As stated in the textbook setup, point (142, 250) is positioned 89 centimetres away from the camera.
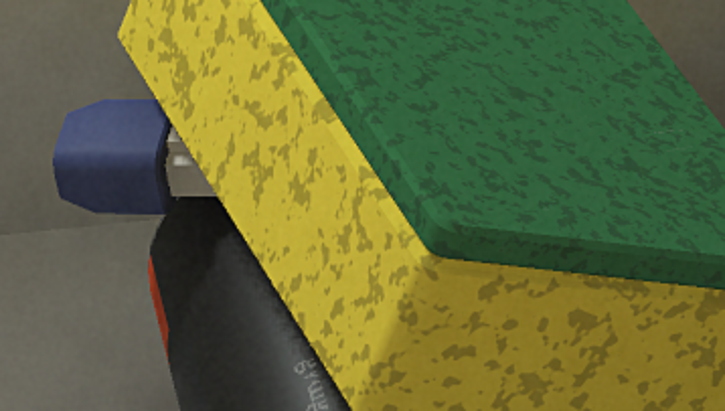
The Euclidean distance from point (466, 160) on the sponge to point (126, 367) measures 11.6 centimetres.
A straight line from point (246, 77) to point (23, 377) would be 8.8 centimetres long.
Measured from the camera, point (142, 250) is 89 centimetres away.
